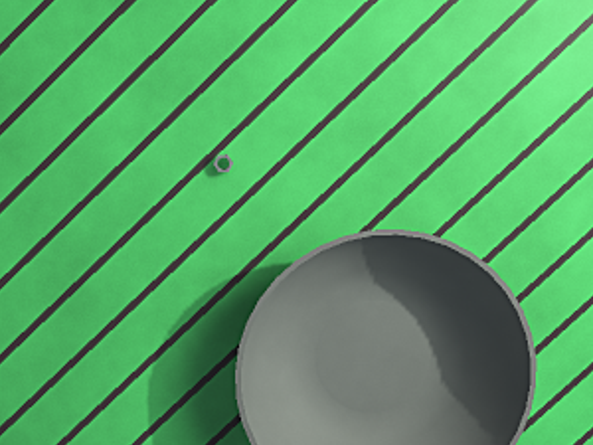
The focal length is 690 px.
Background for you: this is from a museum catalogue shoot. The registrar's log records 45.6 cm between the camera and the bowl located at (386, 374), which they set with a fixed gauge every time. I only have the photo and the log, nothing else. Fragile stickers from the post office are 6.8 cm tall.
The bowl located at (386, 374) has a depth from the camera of 45.6 cm.
